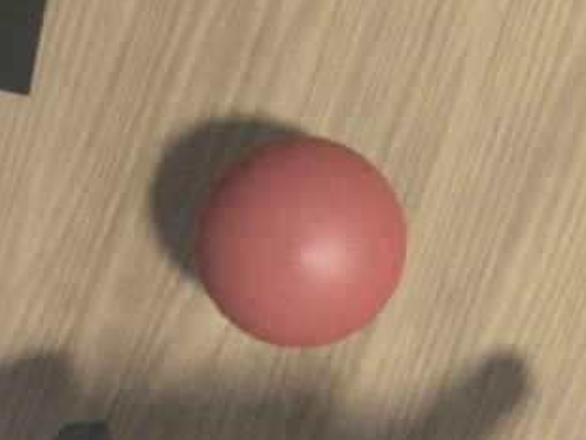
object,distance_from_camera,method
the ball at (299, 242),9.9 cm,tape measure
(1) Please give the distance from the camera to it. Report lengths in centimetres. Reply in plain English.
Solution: Relative to the camera, the ball at (299, 242) sits at a depth of 9.9 cm.
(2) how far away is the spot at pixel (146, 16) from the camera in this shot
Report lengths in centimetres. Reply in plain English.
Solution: The camera depth at the spot at pixel (146, 16) is 12.9 cm.
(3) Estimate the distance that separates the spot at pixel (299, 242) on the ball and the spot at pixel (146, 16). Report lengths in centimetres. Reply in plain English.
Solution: Taking depth into account, the spot at pixel (299, 242) on the ball and the spot at pixel (146, 16) are 5.4 cm apart.
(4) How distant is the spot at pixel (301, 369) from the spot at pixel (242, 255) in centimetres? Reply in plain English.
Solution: The spot at pixel (242, 255) and the spot at pixel (301, 369) are 3.9 cm apart.
